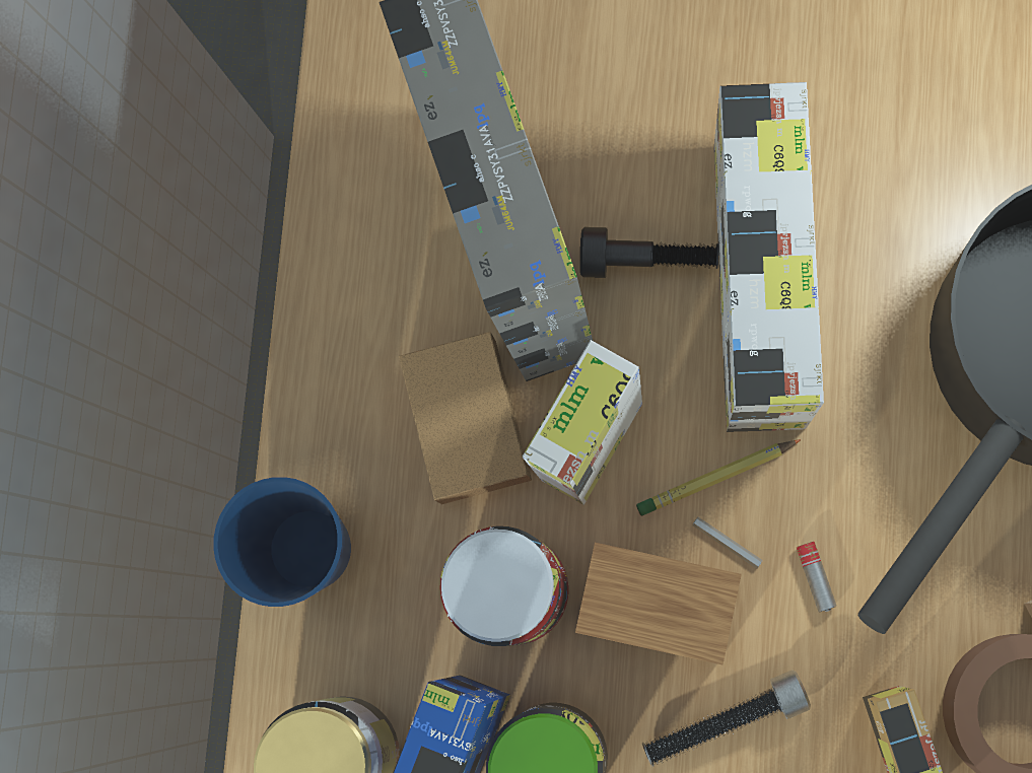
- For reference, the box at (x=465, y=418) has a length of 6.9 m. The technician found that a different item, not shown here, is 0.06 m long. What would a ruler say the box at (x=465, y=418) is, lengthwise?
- It looks closer to 0.11 m, so I'd double-check that 6.9 m.
